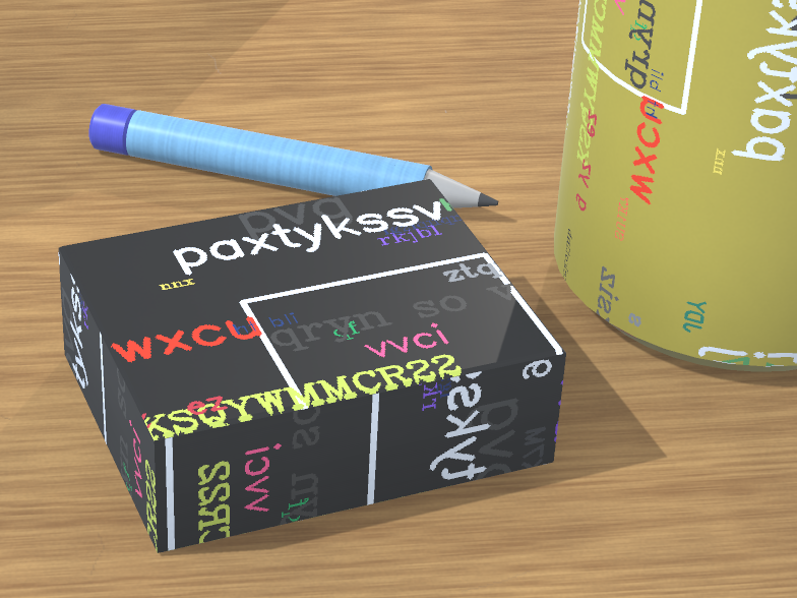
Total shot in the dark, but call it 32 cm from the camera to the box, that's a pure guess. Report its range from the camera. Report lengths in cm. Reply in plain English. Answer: It's 41.4 centimetres away.
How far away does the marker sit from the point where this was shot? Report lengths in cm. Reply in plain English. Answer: About 51.4 centimetres from the camera.
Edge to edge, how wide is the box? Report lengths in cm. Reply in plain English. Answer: That'd be about 9.3 centimetres.
